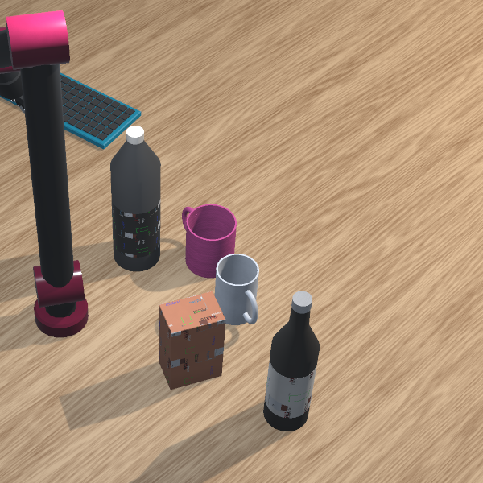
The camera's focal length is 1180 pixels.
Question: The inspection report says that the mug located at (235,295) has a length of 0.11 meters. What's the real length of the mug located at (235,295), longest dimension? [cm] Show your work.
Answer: Actual span = 11.0 cm (from the question)
There's nothing to calculate: the length is 11.0 cm.
